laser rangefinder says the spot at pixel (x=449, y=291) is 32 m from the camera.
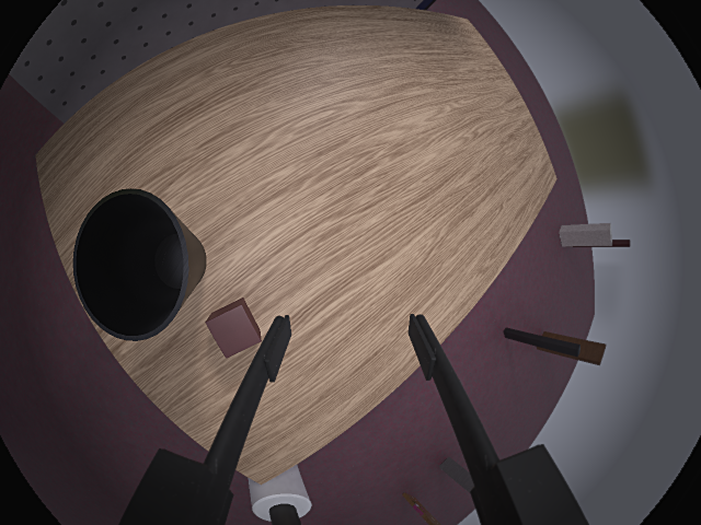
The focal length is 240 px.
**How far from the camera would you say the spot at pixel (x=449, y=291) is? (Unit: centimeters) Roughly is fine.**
It looks closer to 32 centimetres, so I'd double-check that 32 m.

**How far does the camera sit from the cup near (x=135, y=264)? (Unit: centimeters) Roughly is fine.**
15 centimetres

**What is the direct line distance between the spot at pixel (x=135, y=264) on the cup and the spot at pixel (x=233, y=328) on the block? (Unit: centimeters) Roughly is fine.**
10 centimetres

